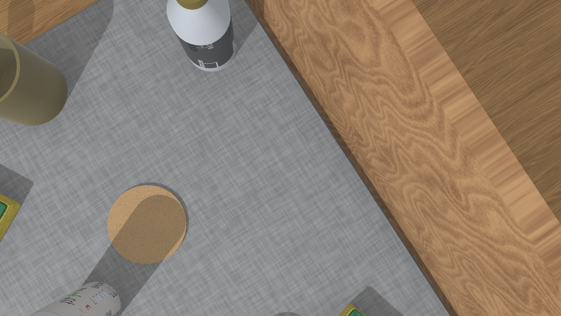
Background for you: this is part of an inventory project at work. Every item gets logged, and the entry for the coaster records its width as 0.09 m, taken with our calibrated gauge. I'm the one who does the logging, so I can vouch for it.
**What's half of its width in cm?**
4.5 centimeters

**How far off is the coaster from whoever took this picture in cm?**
53.7 centimeters

